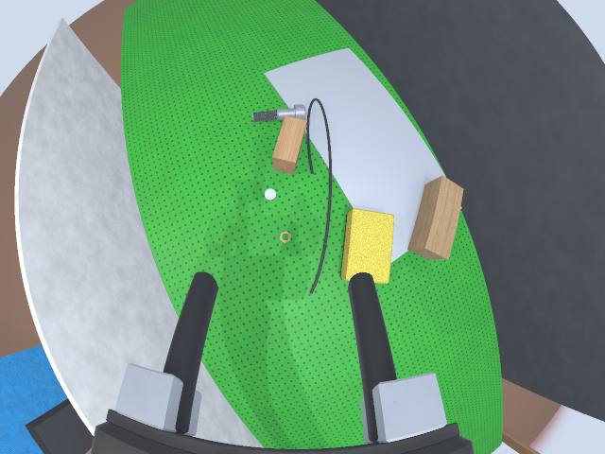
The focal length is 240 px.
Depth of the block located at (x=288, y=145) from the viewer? 321 mm
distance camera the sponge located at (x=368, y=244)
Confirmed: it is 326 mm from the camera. 326 mm
